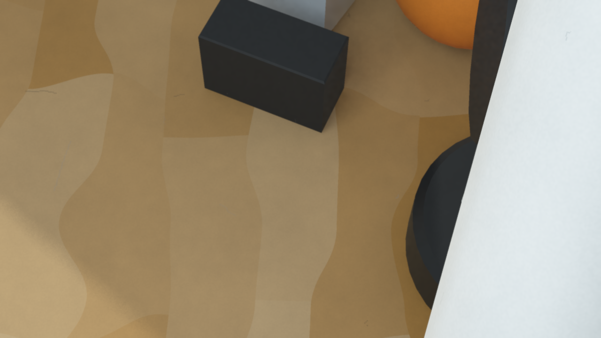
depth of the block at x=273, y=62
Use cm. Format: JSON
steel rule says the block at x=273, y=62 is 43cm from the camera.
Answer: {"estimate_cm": 43}
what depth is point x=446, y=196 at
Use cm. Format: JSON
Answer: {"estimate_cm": 40.9}
